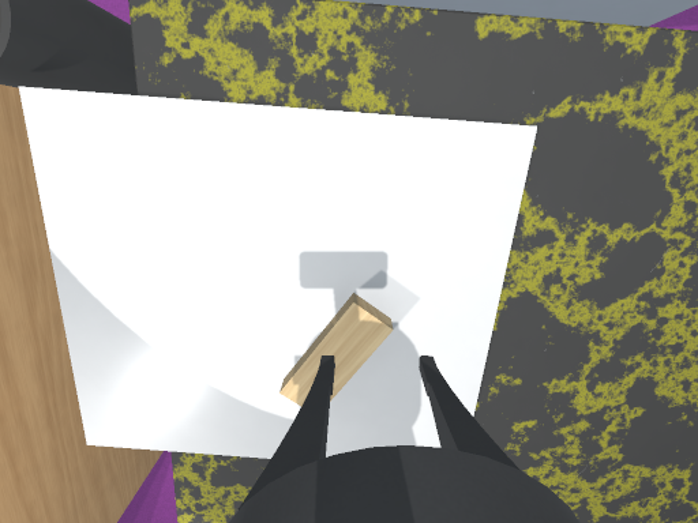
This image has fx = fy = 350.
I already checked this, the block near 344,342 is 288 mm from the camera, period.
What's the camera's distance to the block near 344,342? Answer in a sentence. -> Seen from the camera, the block near 344,342 lies at a depth of 288 mm.
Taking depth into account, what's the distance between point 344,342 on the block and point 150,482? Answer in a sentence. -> The Euclidean distance from point 344,342 on the block to point 150,482 measures 1462 mm.
